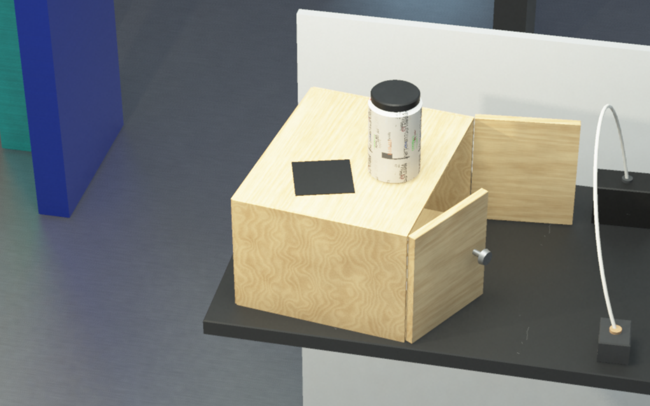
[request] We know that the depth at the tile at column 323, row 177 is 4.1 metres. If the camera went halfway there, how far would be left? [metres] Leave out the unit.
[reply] 2.05
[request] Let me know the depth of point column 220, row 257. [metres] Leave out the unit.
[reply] 6.49
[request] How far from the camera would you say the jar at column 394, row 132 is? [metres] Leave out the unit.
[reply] 4
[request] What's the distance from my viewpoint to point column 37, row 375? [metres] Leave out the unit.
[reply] 5.98
